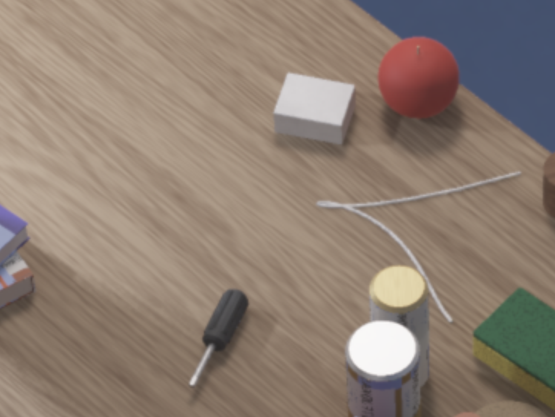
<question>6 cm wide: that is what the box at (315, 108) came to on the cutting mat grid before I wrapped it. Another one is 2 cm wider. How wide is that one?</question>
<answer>8 cm</answer>
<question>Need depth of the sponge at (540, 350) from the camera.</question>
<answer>270 cm</answer>
